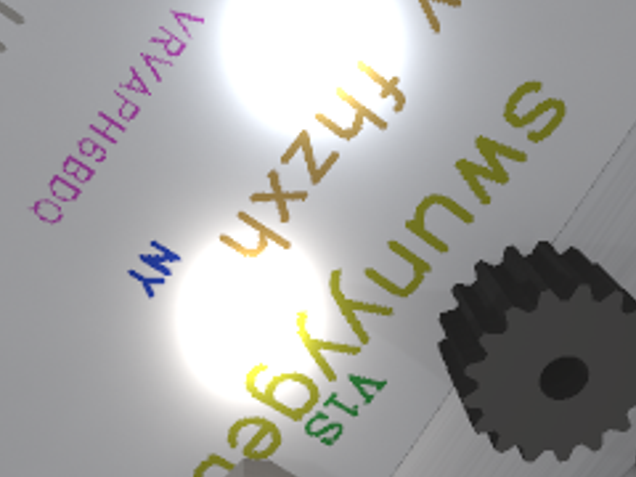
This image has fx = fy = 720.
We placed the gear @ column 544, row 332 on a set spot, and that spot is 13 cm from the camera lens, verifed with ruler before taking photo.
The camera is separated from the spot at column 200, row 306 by 14.4 cm.
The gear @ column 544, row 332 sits 13 cm from the camera.
